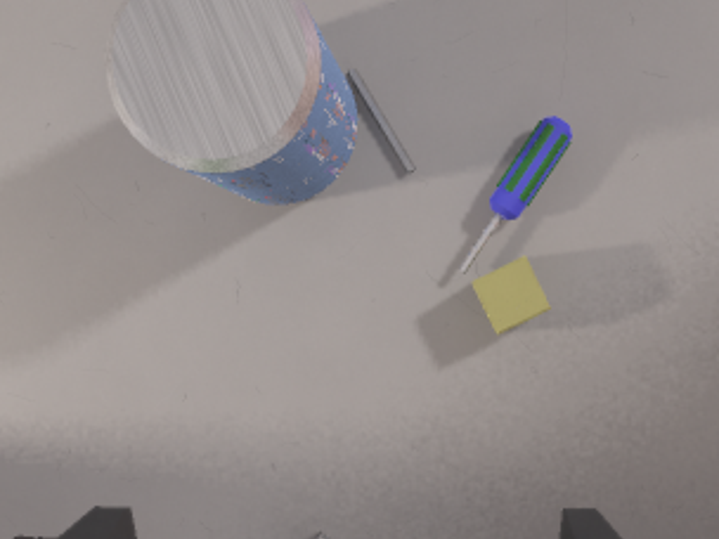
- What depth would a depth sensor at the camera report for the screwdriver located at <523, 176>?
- 15.1 inches
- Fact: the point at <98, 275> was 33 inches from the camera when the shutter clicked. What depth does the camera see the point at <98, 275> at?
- 33 inches
